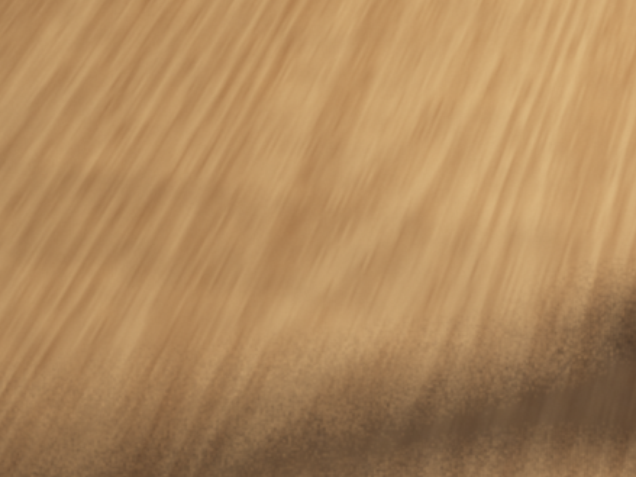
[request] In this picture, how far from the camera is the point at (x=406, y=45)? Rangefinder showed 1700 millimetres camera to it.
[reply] 1700 millimetres
